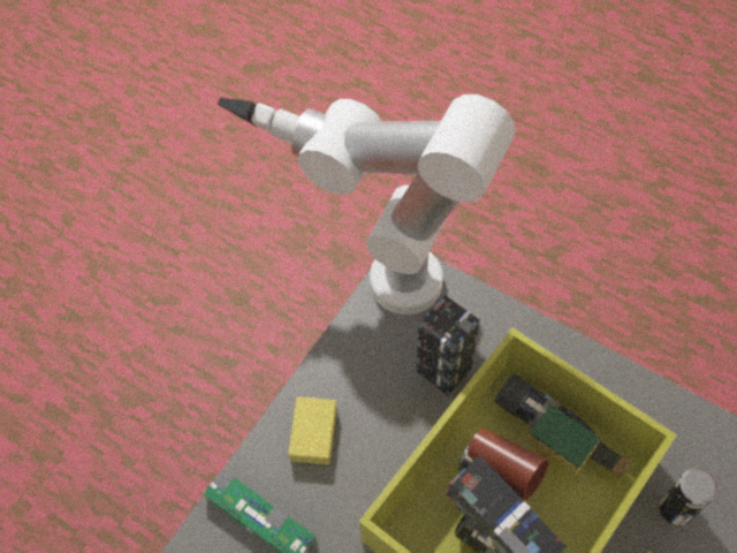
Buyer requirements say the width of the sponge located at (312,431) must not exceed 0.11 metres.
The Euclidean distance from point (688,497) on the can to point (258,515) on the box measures 0.65 metres.
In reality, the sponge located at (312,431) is 0.07 metres wide.
